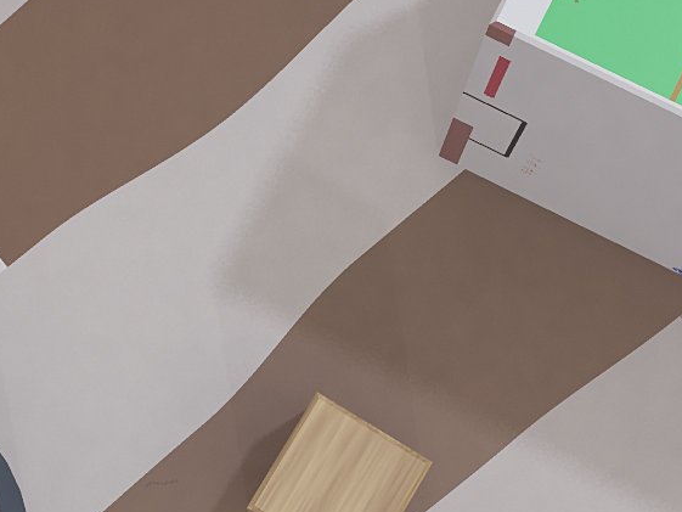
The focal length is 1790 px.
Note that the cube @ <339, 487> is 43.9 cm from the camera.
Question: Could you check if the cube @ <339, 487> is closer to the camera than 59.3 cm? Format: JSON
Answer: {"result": true}

